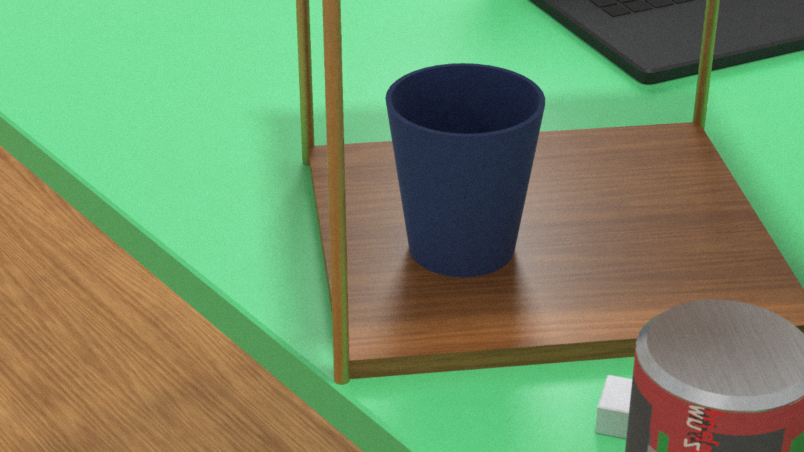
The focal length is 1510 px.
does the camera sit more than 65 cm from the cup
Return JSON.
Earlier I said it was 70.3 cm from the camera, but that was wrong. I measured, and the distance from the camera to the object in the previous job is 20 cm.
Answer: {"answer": true}
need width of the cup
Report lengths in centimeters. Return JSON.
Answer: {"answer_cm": 7.3}
